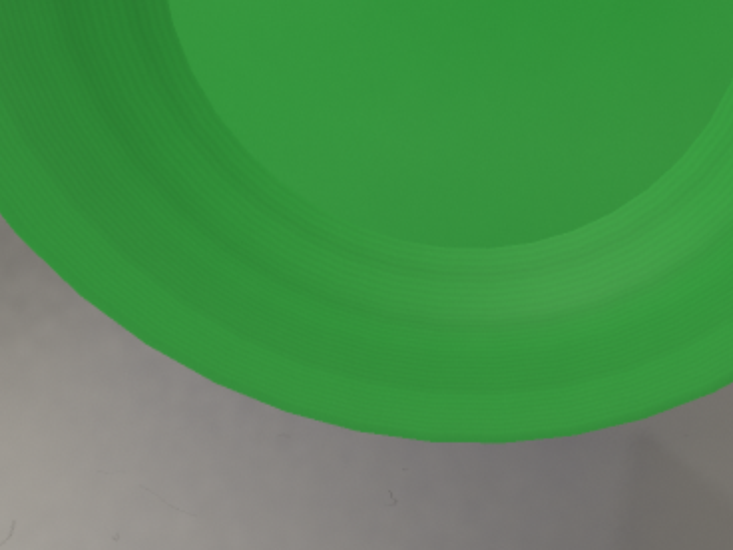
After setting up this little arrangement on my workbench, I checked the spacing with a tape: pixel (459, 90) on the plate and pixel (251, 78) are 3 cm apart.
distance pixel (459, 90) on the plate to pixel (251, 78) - 3 cm
